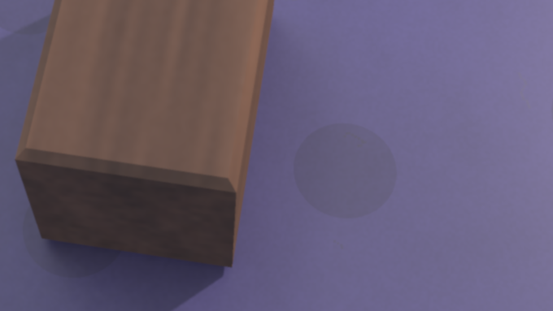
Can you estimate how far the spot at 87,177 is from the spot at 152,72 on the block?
Looks like 19 mm.
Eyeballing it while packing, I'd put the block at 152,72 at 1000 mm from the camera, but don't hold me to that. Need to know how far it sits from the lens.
Somewhere near 193 mm.
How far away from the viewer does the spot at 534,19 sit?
The spot at 534,19 sits about 243 mm away.
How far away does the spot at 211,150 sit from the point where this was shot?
Roughly 188 mm.
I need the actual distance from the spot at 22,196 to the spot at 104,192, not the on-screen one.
Looks like 34 mm.
